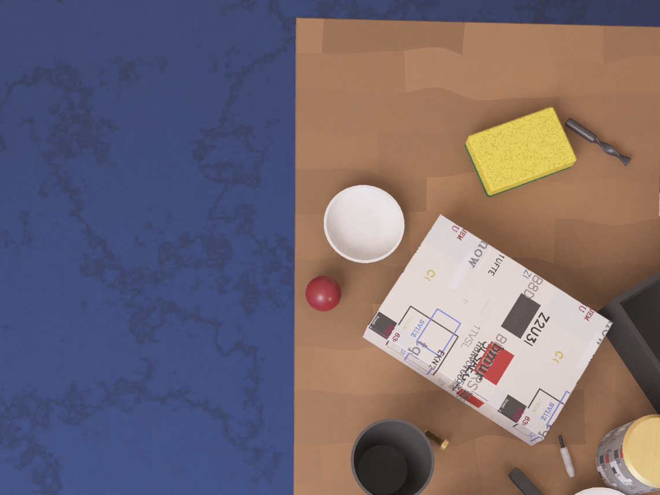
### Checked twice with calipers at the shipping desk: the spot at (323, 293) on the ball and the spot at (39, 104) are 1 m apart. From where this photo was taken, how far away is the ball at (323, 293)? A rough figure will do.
~1.2 m

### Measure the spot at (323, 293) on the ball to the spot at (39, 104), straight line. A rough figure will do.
1 m

